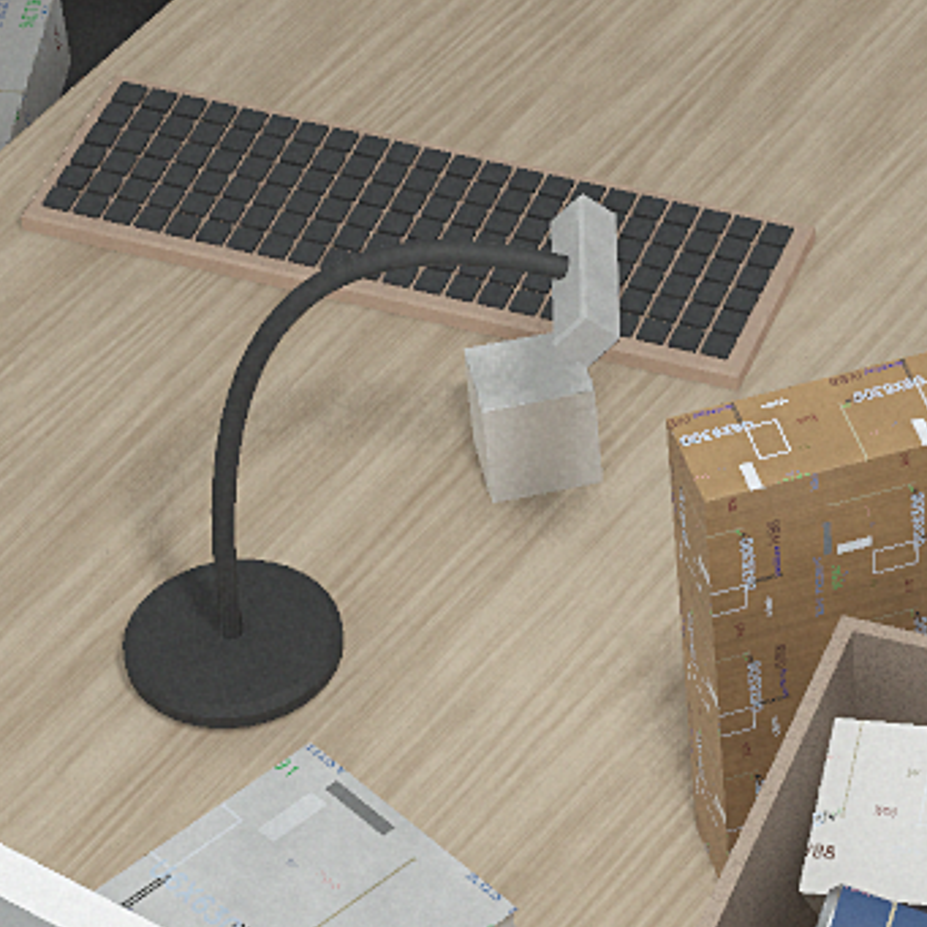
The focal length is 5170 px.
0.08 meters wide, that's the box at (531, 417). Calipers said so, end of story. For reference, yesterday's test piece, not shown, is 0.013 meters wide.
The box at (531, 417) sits 3.39 meters from the camera.
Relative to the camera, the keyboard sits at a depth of 3.61 meters.
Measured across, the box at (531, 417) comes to 0.08 meters.
